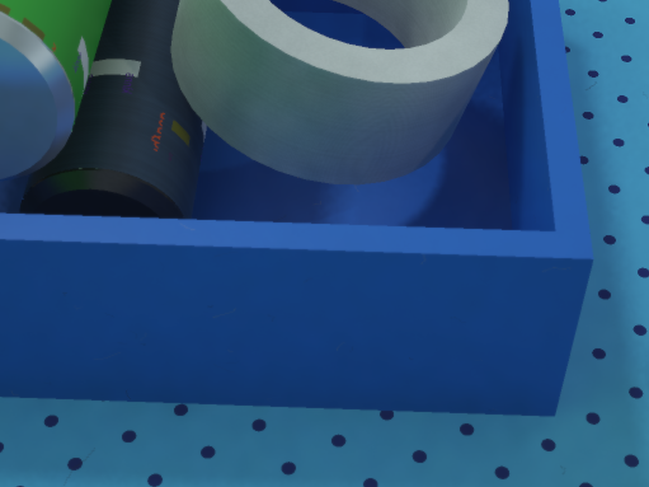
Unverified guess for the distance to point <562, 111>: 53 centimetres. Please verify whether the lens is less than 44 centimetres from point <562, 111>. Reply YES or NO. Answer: YES
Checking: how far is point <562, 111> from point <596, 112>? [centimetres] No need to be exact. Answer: 12
